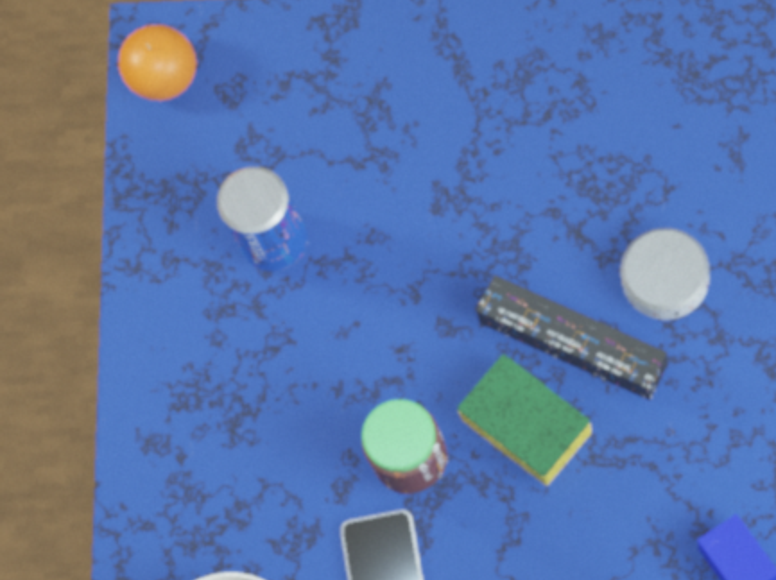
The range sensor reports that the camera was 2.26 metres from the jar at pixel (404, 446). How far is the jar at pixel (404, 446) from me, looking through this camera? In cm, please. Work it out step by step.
Depth = 226.0 cm (your figure)
There's nothing to calculate: the depth is 226.0 cm.
